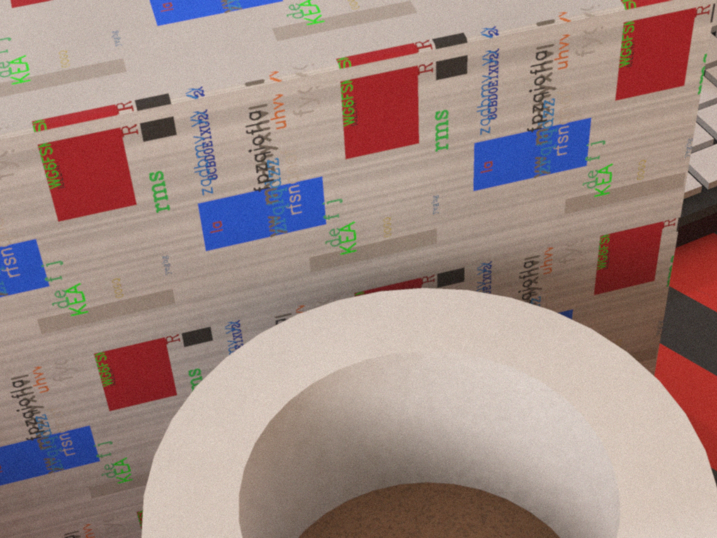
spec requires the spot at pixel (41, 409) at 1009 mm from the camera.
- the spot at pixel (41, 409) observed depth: 334 mm
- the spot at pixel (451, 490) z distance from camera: 334 mm
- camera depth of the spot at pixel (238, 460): 283 mm
